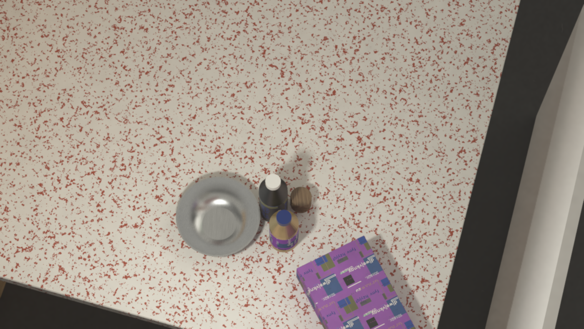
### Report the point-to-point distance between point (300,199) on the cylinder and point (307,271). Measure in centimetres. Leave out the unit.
16

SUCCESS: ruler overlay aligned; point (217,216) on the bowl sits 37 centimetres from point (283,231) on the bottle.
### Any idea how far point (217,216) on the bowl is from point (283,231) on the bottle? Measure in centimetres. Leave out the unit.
37

